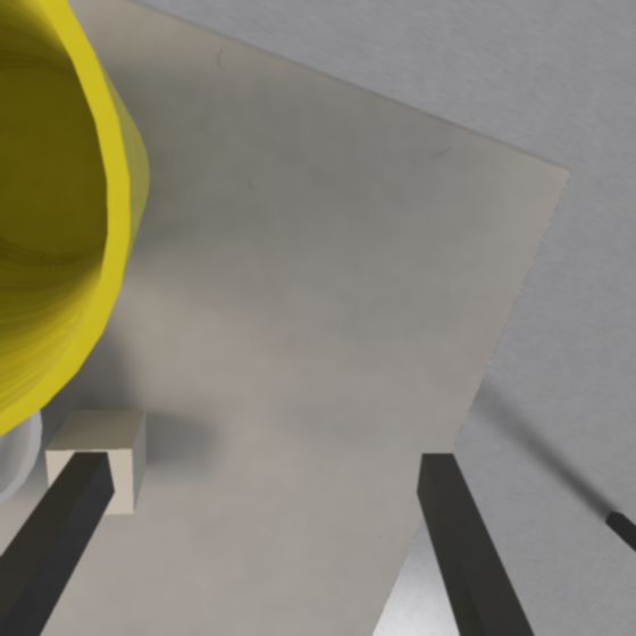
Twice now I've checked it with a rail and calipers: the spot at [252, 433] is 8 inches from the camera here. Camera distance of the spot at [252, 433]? 8 inches
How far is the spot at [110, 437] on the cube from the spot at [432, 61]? approximately 43.9 inches
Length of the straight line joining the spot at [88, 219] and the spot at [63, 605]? approximately 7.1 inches
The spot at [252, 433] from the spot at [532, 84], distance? approximately 47.3 inches
